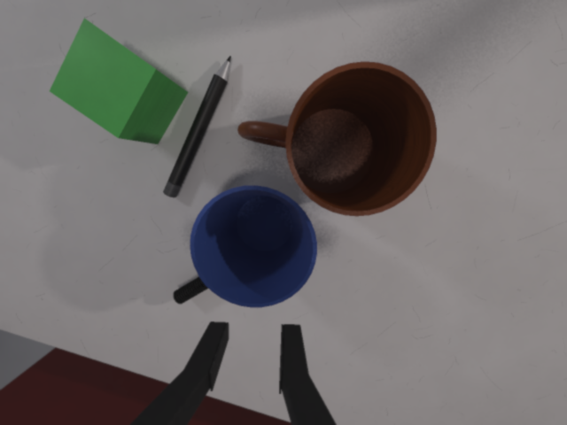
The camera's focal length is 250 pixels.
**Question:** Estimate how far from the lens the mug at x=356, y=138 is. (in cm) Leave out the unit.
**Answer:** 23.6

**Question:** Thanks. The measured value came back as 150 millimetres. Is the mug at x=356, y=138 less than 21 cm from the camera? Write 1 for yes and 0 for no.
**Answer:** 1

